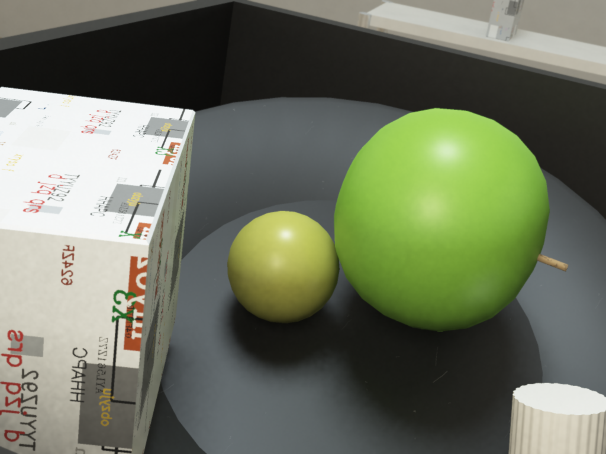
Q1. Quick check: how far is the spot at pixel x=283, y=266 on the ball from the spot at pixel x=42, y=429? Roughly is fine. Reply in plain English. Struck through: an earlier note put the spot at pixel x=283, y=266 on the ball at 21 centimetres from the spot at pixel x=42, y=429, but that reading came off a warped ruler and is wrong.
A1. roughly 13 centimetres

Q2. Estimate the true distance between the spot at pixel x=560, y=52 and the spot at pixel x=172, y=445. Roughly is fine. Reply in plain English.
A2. Looks like 143 centimetres.

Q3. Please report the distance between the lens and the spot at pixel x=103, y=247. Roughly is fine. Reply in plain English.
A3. It's about 22 centimetres away.

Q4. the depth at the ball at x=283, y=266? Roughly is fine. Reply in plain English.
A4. Close to 34 centimetres.

